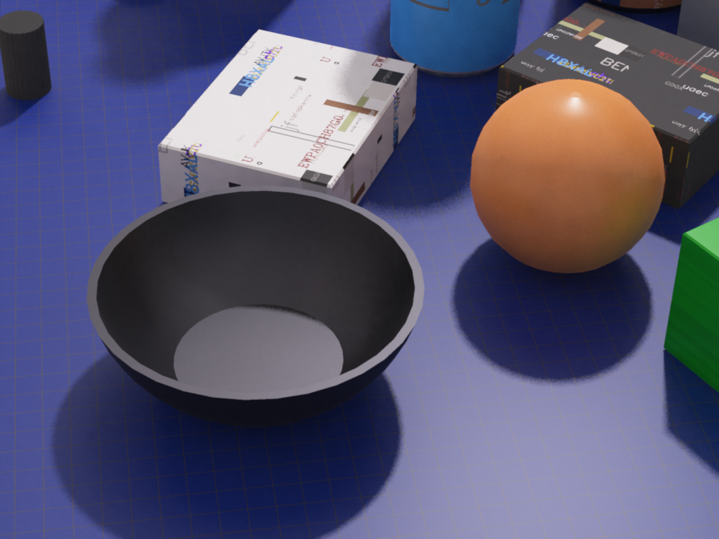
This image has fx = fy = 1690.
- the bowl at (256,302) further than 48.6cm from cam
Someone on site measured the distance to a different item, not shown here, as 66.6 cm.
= yes
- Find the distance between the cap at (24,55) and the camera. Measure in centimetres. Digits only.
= 66.3
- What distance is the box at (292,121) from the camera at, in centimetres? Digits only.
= 62
